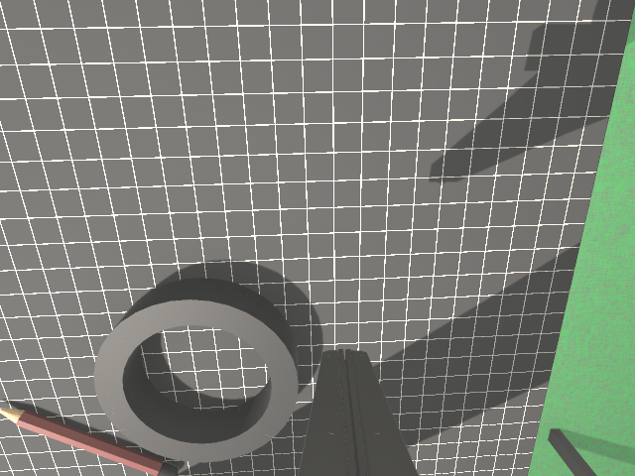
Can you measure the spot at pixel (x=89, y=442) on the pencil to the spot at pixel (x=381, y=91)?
26 cm

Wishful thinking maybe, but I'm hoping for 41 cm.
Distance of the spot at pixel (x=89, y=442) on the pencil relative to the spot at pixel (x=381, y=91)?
26 cm

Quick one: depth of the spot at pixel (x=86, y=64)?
16 cm

